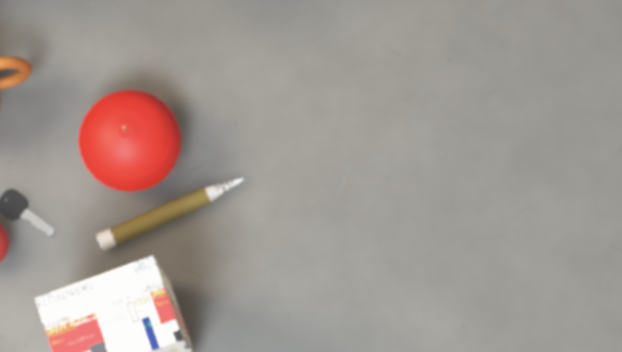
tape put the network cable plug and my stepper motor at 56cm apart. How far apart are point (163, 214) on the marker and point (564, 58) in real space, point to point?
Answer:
36.9cm
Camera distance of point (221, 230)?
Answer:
122.4cm
